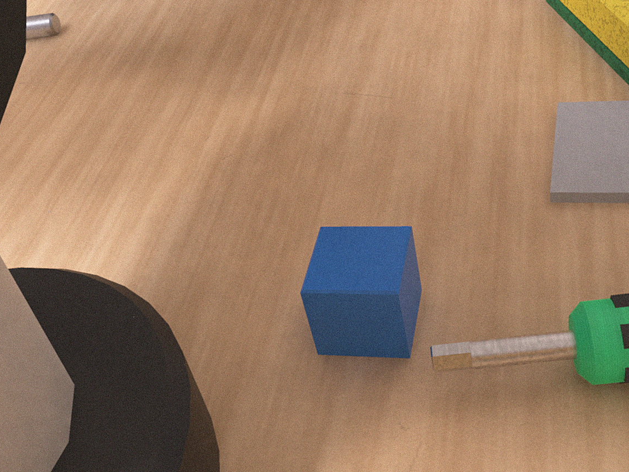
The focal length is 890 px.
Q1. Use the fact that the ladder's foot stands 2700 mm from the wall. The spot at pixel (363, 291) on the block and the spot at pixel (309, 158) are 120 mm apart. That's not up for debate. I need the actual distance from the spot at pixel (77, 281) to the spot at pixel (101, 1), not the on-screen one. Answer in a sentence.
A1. The Euclidean distance from the spot at pixel (77, 281) to the spot at pixel (101, 1) measures 307 mm.

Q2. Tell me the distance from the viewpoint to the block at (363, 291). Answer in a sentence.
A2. Along the camera's viewing axis, the block at (363, 291) is 265 mm out.

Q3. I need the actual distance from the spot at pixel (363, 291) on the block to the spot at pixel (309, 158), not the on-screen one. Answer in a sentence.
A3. Measured in 3D, the distance from the spot at pixel (363, 291) on the block to the spot at pixel (309, 158) is 120 mm.

